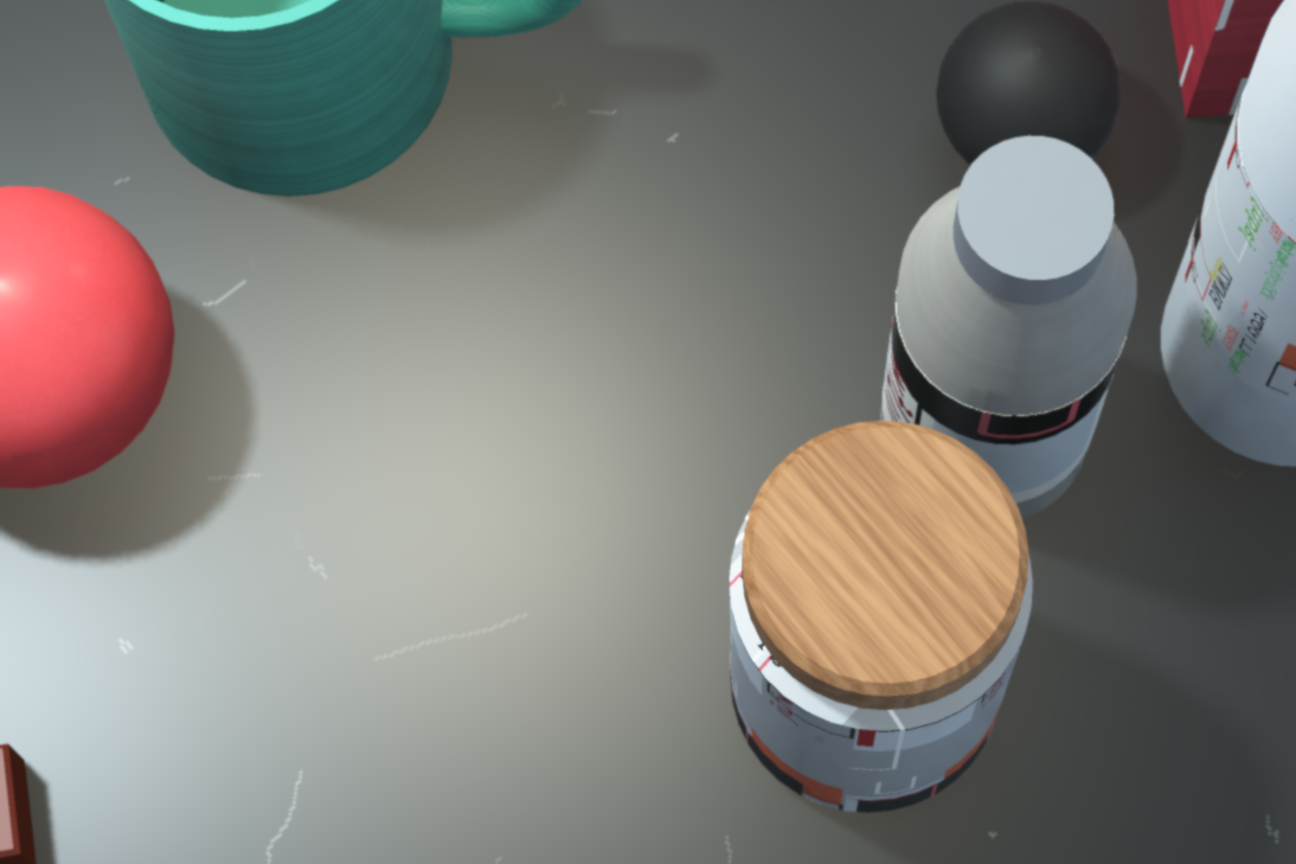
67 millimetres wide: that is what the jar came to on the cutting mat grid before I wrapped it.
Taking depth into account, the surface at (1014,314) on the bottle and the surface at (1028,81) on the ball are 121 millimetres apart.
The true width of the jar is 67 millimetres.
